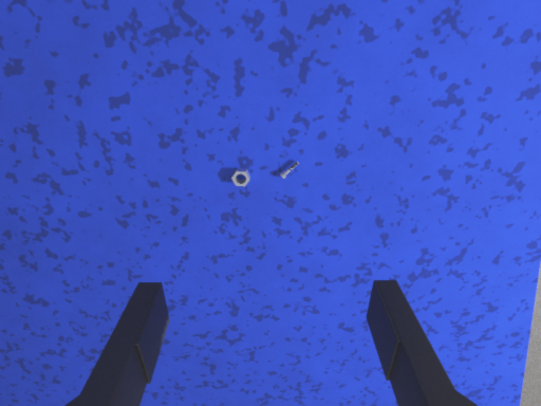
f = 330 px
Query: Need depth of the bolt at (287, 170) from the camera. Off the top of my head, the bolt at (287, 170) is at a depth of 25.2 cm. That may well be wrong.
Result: 26.8 cm
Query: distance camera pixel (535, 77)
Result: 23.7 cm
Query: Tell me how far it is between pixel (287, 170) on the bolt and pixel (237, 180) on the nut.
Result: 4.2 cm
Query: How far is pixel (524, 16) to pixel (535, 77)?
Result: 4.4 cm
